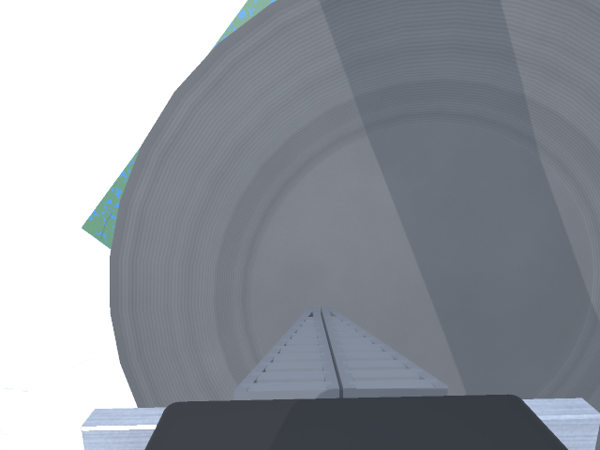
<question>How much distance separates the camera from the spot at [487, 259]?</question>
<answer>roughly 0.156 meters</answer>
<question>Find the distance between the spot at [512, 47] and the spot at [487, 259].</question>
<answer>roughly 0.085 meters</answer>
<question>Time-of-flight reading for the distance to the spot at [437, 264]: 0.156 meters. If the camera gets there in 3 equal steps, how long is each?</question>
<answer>0.052 meters</answer>
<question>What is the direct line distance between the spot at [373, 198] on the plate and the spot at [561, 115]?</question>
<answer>roughly 0.079 meters</answer>
